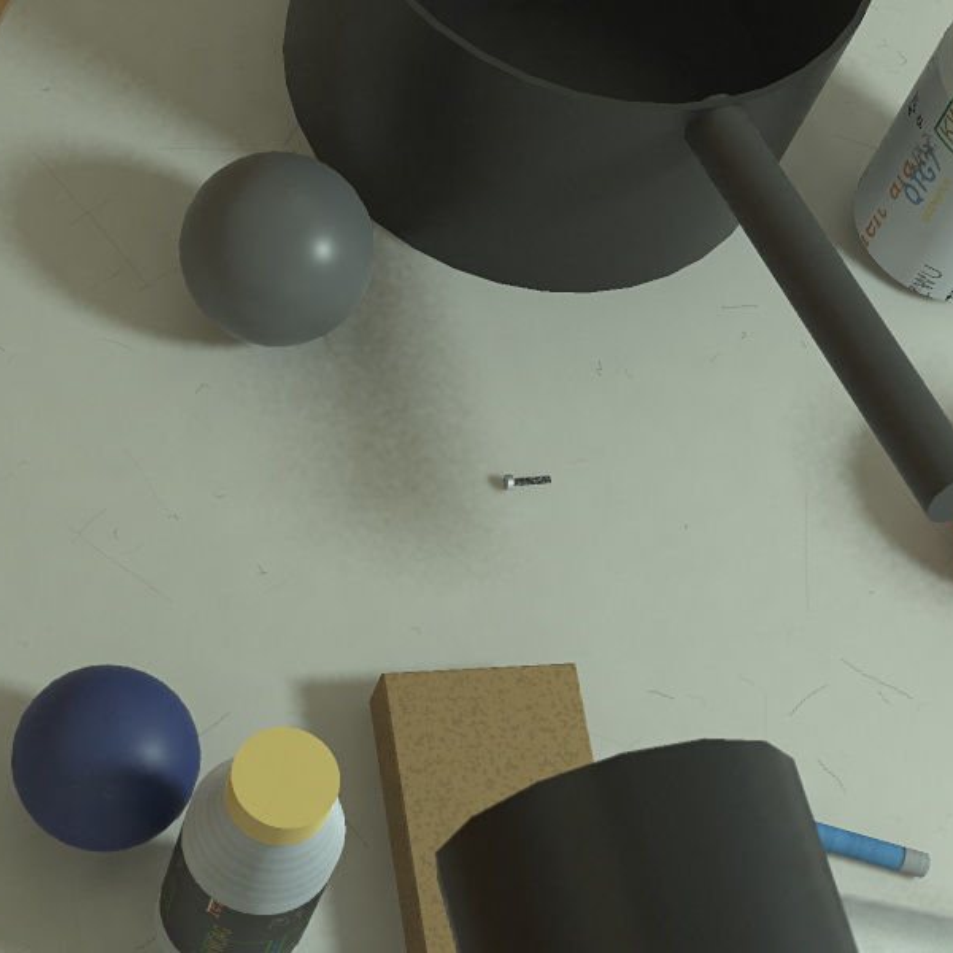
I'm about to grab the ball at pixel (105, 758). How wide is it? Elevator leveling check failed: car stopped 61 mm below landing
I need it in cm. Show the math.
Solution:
Depth ≈ 79.4 cm
Edges: (39, 825), (172, 691)
Size in the image = sqrt((172 - 39)^2 + (825 - 691)^2) = 189 px
Focal length ≈ 2650 px
Physical size = depth * size in the image / focal length = 79.4 * 189 / 2650 = 5.7 cm
